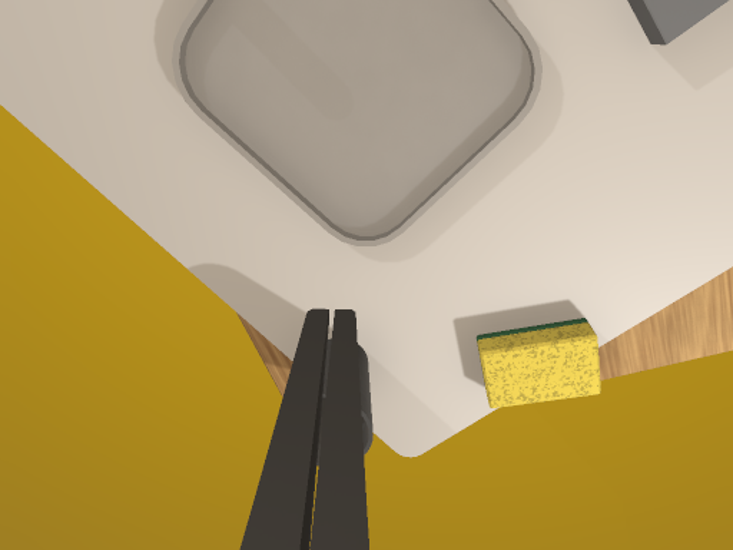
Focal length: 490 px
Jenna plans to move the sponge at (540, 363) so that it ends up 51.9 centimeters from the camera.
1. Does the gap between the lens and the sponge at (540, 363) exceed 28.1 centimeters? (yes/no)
Yes
